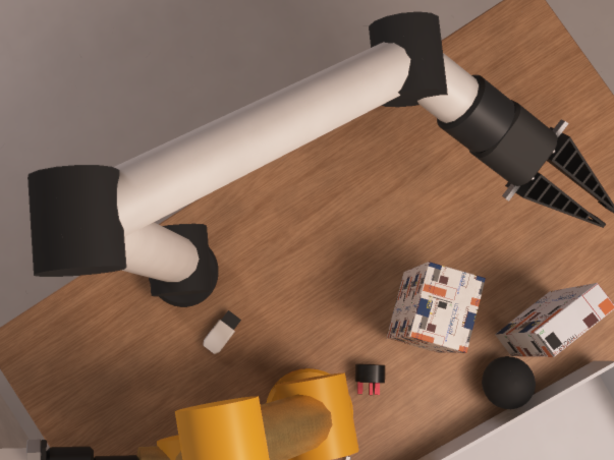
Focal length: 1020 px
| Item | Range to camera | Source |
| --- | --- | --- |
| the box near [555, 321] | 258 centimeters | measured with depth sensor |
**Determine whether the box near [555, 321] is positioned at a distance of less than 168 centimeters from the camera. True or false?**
False.

